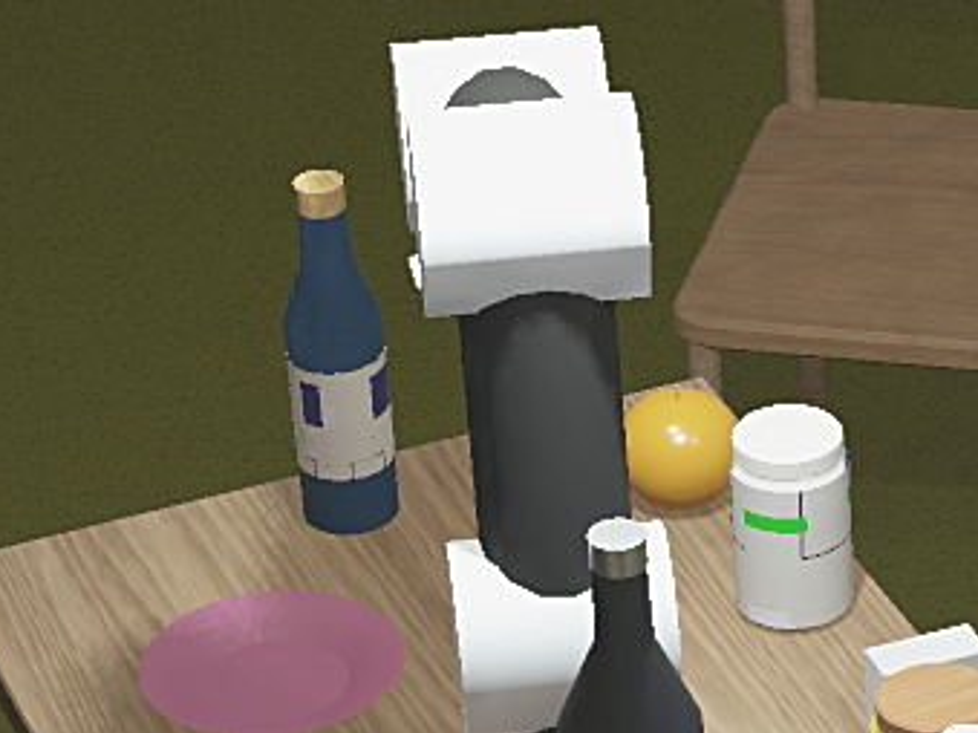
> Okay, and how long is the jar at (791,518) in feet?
0.4
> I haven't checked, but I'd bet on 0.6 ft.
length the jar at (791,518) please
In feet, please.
0.4
